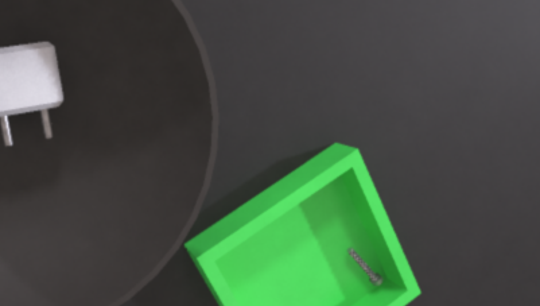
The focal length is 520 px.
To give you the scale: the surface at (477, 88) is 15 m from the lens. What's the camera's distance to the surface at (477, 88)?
Roughly 14.7 inches. The 15 m figure must have the wrong number or unit.
